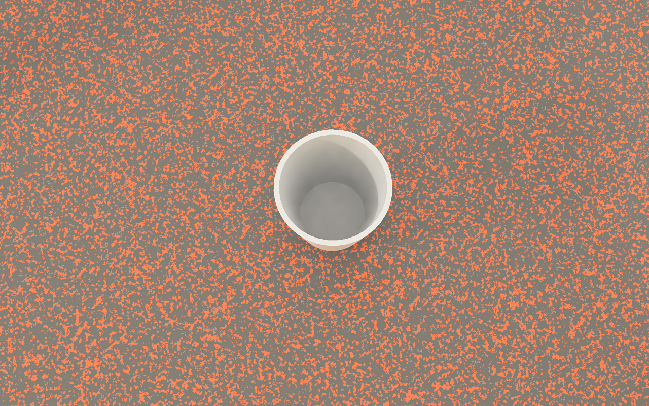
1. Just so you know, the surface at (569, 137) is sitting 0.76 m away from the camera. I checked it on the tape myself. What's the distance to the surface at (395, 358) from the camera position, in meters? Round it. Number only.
0.73
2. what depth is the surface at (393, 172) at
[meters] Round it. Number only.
0.75
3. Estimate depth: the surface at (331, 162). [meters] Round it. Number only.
0.71
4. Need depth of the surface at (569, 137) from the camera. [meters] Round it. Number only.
0.76
